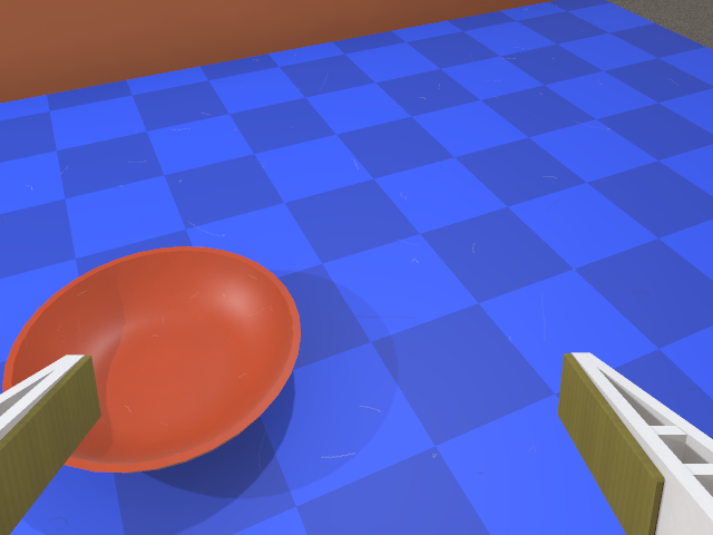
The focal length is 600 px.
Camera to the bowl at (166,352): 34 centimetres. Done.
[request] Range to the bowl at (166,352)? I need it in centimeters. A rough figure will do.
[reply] 34 centimetres
